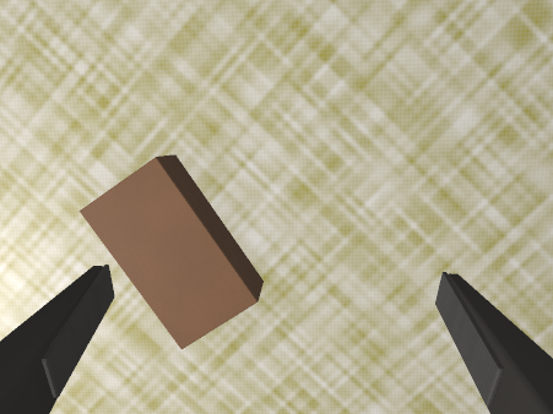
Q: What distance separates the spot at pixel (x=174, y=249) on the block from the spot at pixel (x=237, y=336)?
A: Around 6 centimetres
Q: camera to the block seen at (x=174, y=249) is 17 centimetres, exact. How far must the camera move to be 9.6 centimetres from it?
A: 7.4 centimetres
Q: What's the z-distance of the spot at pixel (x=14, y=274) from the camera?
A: Around 20.4 centimetres
